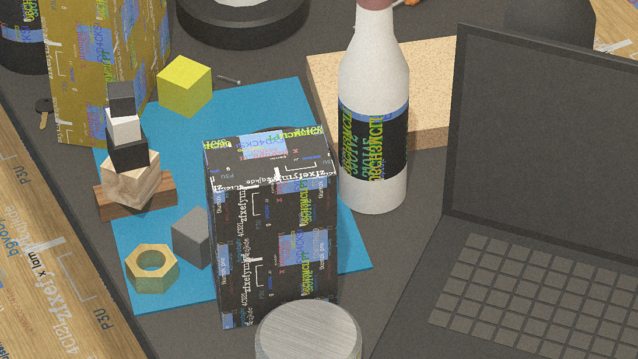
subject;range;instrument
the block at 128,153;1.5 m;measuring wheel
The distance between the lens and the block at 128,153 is 1.5 m.
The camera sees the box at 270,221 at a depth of 1.4 m.
